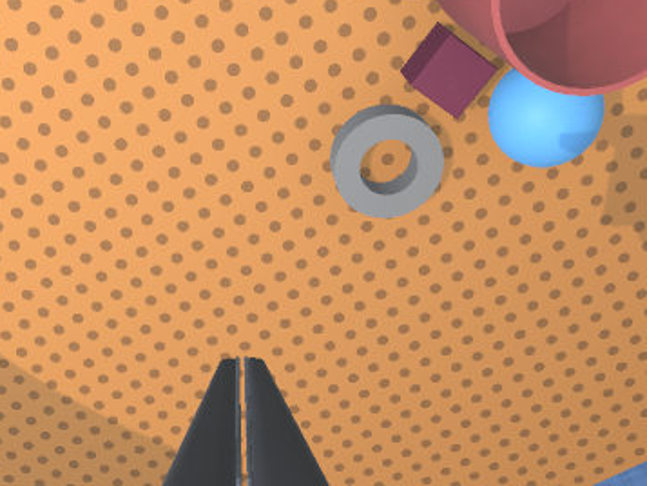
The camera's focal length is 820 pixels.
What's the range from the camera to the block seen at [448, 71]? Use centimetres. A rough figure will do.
43 cm.

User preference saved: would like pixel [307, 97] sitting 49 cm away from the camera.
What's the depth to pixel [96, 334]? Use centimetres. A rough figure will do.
51 cm.

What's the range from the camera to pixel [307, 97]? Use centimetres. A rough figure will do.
46 cm.

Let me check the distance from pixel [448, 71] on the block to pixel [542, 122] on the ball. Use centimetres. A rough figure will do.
5 cm.

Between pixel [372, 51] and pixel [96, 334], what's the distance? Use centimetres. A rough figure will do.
24 cm.

